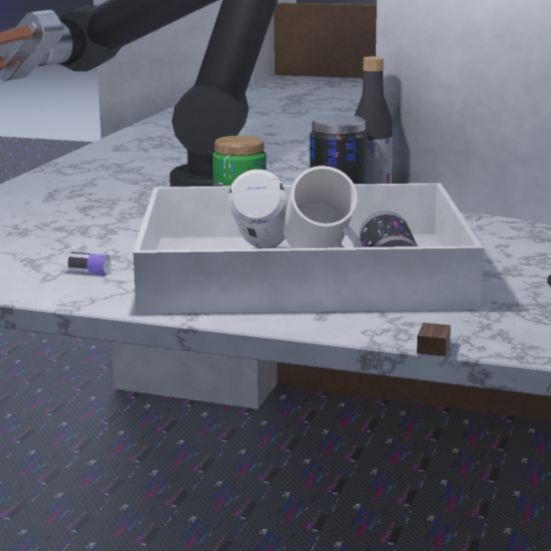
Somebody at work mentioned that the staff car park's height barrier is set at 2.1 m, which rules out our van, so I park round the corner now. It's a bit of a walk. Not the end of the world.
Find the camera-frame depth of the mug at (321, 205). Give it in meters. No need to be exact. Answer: 1.42
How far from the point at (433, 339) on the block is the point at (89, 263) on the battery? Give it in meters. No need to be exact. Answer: 0.48
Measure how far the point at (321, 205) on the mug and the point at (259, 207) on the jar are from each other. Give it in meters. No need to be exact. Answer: 0.09
